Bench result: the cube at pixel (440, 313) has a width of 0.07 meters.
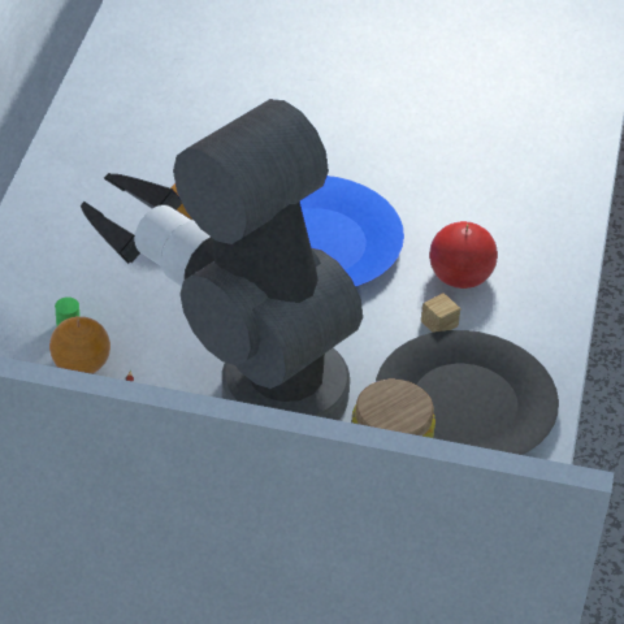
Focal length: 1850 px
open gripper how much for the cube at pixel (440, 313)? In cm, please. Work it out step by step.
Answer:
Actual size = 7.0 cm (from the question)
Answer: 7.0 cm
